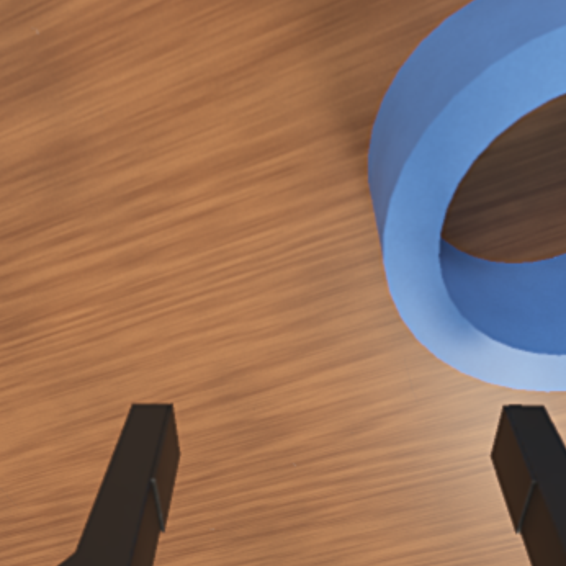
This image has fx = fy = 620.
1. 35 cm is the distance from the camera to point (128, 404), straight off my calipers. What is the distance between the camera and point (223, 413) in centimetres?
35.1cm
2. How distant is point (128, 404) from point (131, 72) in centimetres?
18.4cm
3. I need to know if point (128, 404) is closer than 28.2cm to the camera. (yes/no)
no
